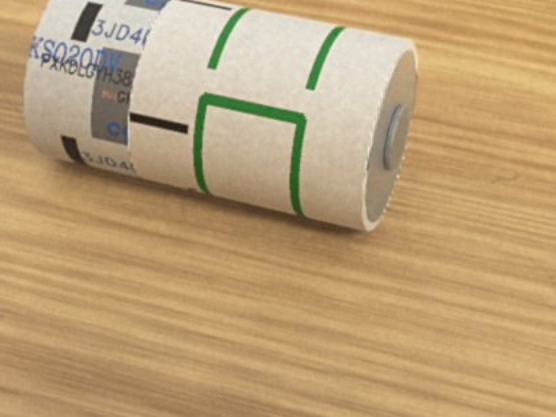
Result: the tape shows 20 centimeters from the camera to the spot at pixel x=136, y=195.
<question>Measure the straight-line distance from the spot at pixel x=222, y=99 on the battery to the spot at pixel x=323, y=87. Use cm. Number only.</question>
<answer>1.3</answer>
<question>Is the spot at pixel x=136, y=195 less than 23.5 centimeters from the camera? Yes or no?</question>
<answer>yes</answer>
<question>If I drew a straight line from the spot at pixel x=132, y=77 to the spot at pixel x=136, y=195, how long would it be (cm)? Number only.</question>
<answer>2</answer>
